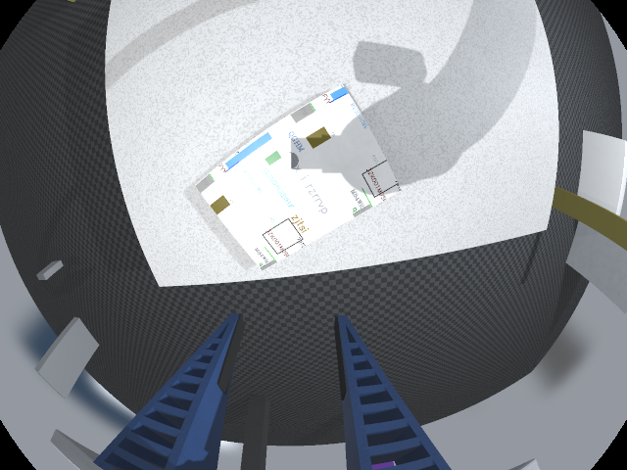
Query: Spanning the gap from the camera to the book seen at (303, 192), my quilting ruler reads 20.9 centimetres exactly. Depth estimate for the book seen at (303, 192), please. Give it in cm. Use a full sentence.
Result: The camera depth at the book seen at (303, 192) is 20.9 centimetres.
